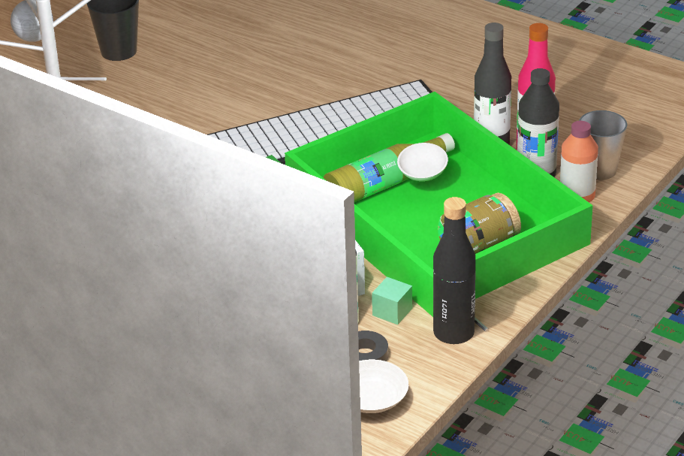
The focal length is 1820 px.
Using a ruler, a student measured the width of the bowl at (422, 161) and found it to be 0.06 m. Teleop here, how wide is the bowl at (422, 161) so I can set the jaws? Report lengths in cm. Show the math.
True size ≈ 6.0 cm, as given
There's nothing to calculate: the width is 6.0 cm.
